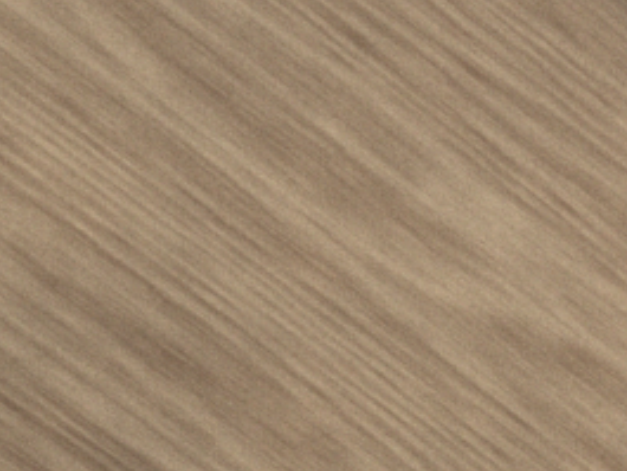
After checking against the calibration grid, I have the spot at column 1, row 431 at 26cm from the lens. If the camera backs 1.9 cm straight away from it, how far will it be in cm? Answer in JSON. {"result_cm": 27.9}
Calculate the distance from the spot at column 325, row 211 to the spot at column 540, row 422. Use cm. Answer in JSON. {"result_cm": 7.7}
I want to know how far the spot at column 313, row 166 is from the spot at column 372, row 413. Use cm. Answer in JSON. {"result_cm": 6.4}
